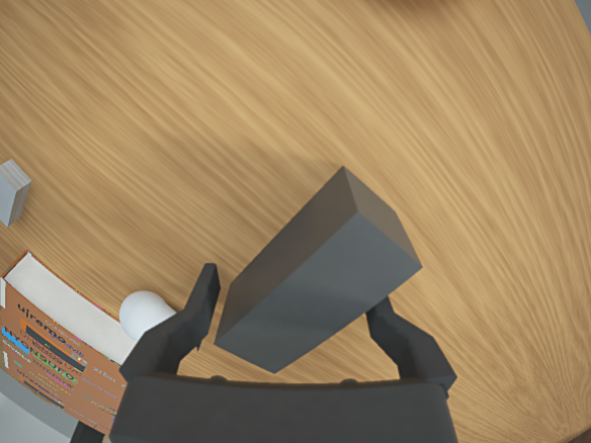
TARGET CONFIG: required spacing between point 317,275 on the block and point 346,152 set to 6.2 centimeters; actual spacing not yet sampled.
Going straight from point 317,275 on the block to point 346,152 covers 5.3 centimeters.
